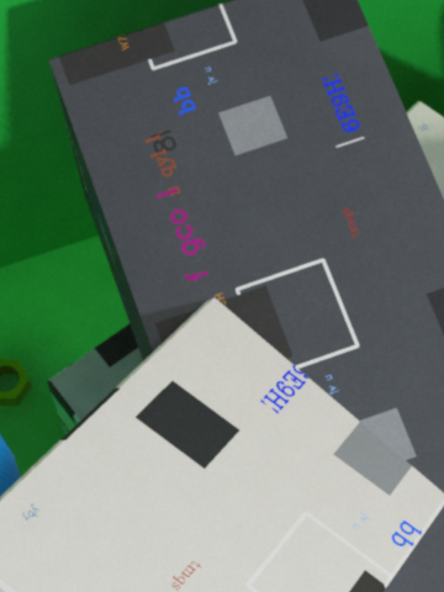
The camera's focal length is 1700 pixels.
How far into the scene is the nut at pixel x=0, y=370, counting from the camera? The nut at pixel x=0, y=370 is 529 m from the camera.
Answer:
About 529 mm, going by the photo. Is 529 m a typo?
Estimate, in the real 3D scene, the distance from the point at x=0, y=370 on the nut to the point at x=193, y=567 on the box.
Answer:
about 223 mm
